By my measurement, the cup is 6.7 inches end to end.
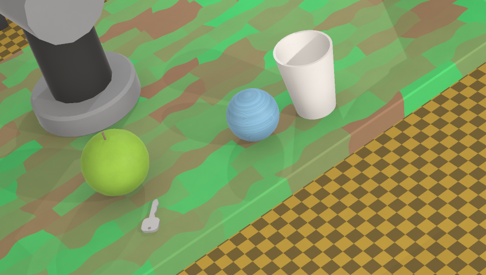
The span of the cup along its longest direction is 6.7 inches.
